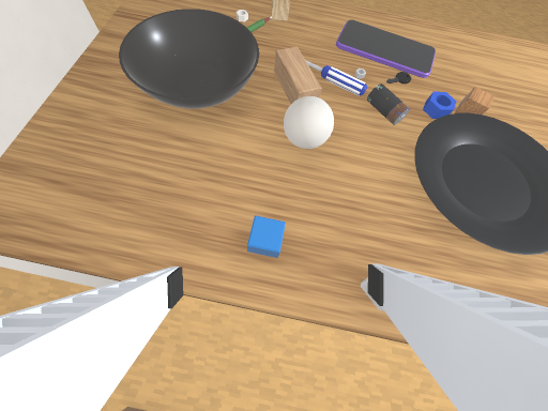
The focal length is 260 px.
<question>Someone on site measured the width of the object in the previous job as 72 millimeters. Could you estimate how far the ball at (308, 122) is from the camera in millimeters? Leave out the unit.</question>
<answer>264</answer>
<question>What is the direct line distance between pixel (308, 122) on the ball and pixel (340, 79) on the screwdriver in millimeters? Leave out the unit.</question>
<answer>131</answer>
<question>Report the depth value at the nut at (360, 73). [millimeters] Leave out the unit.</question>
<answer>374</answer>
